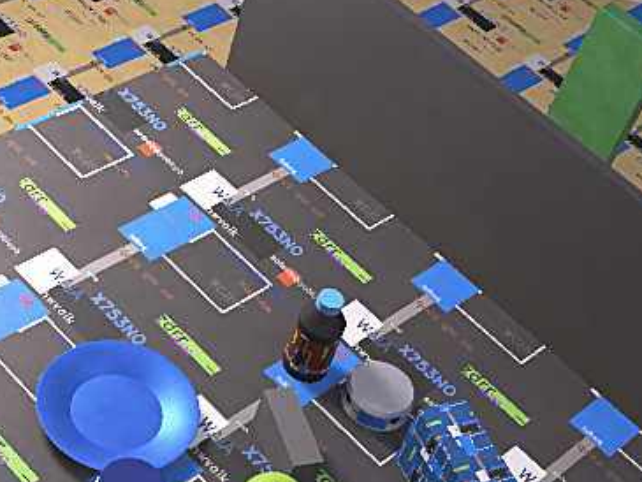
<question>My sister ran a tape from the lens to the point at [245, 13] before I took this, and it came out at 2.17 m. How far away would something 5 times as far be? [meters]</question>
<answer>10.85</answer>
